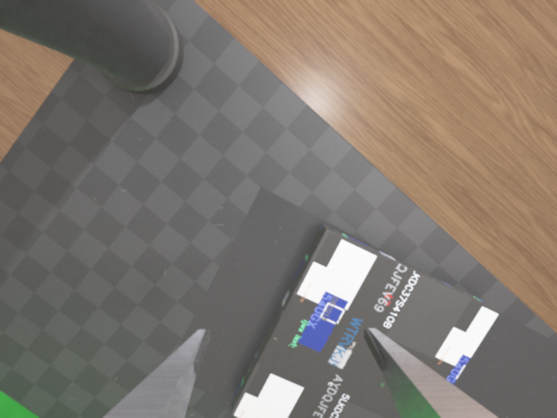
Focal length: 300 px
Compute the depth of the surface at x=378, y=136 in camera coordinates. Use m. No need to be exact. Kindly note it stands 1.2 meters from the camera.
It's 1.2 meters away.
